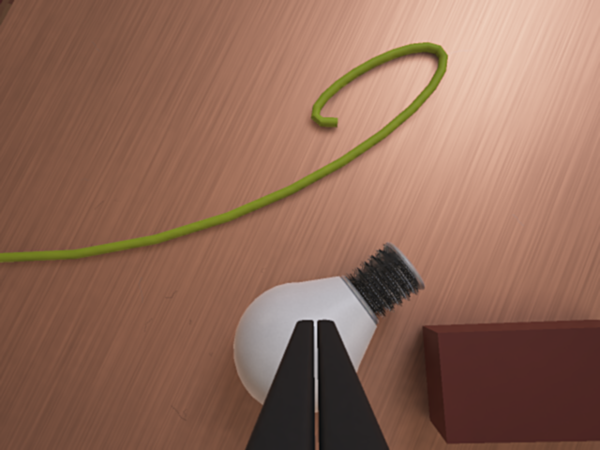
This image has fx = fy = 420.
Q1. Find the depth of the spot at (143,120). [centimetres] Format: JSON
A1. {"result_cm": 22.5}

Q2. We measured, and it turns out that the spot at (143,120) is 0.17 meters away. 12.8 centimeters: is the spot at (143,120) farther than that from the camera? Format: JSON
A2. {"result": true}

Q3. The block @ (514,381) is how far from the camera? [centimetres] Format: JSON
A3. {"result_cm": 12.7}

